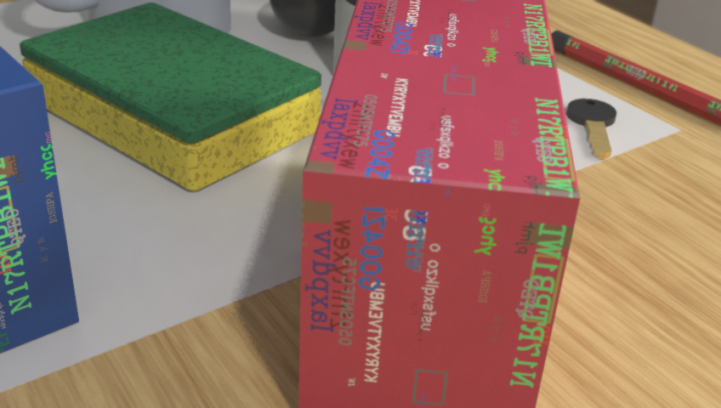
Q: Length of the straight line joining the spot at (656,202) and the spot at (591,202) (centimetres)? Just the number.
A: 2.5
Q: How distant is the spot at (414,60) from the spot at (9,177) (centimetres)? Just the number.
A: 10.8
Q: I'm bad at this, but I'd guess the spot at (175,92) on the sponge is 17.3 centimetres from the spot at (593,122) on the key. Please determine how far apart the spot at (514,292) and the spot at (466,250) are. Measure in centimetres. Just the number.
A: 1.6
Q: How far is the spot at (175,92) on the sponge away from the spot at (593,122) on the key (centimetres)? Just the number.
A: 17.1
